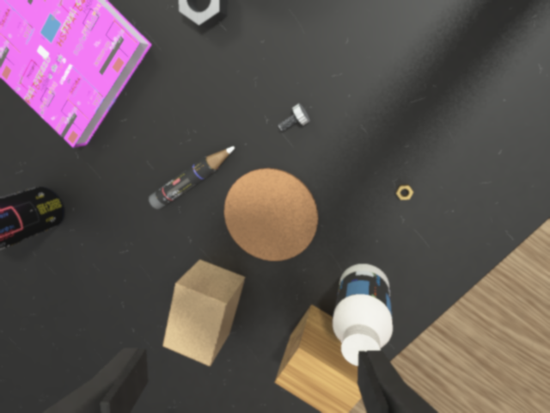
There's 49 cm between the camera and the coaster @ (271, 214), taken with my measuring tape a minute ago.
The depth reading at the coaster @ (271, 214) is 49 cm.
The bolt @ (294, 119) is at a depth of 43.7 cm.
